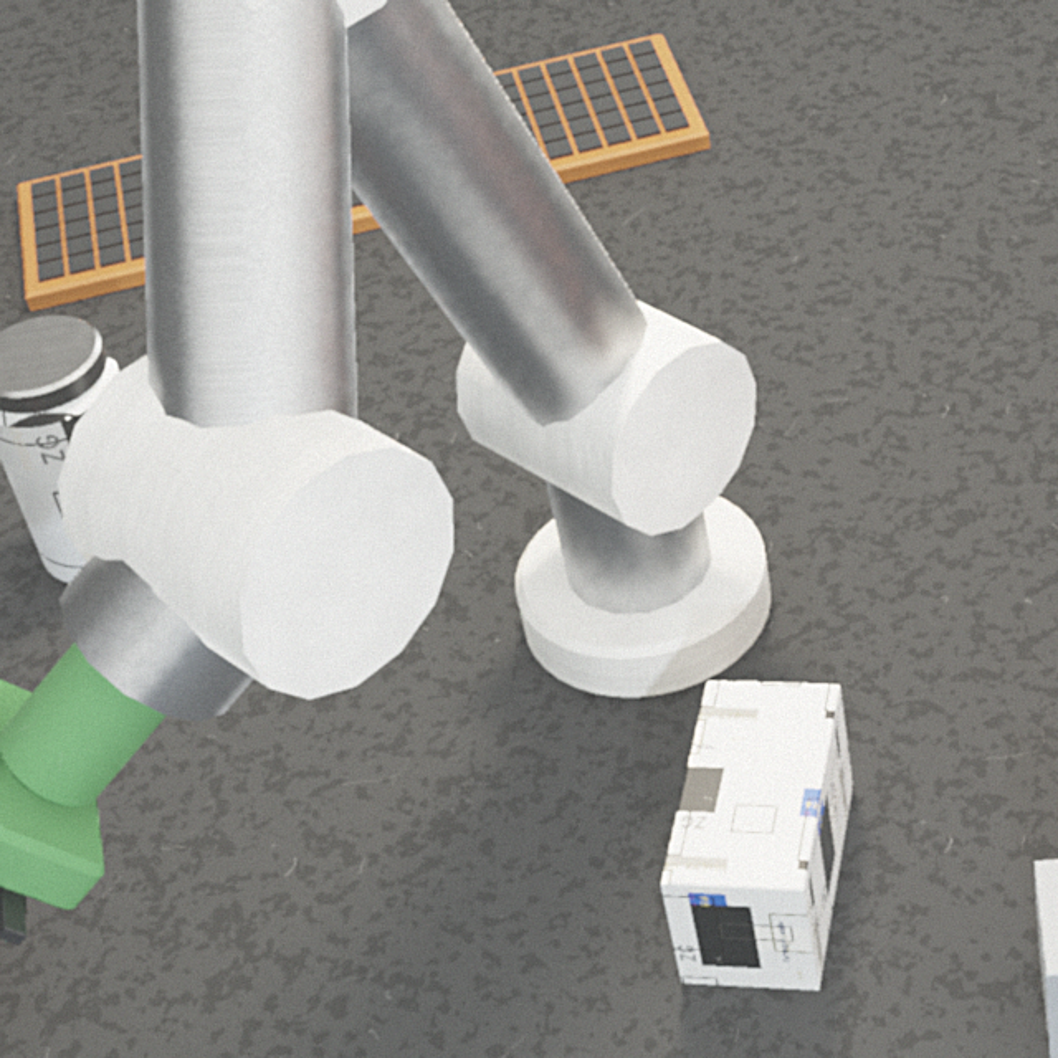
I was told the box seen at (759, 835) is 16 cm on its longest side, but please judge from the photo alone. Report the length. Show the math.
Depth ≈ 113.4 cm
Opposite edges: (732, 983), (781, 683)
Size in pixels = sqrt((781 - 732)^2 + (983 - 683)^2) = 304 px
Focal length ≈ 2520 px
True size = depth * size in pixels / focal length = 113.4 * 304 / 2520 = 13.7 cm
